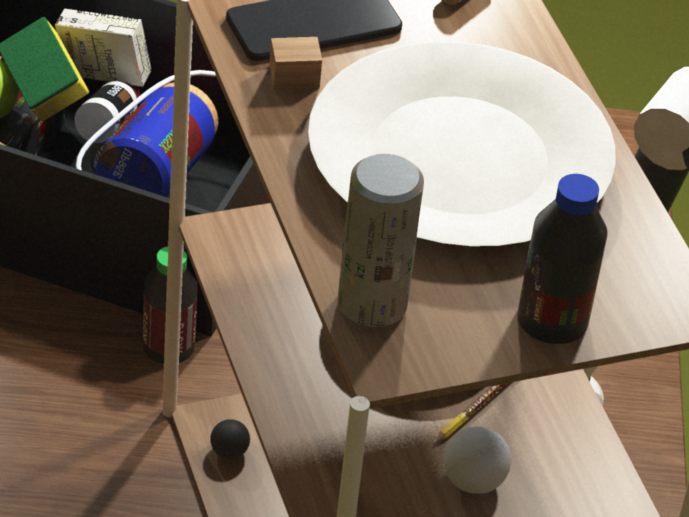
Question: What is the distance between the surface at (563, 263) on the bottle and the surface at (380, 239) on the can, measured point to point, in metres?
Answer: 0.14

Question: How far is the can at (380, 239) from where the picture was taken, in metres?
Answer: 1.71

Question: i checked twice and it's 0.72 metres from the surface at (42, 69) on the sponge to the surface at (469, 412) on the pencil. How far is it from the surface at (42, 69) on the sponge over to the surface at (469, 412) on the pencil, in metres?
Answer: 0.72

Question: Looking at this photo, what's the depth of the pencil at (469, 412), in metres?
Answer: 2.06

